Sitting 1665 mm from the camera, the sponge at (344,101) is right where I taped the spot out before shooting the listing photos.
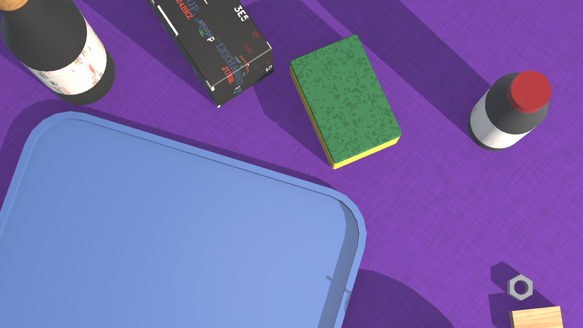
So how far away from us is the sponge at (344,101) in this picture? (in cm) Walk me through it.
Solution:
Depth = 166.5 cm (from the question)
So the depth is 166.5 cm.
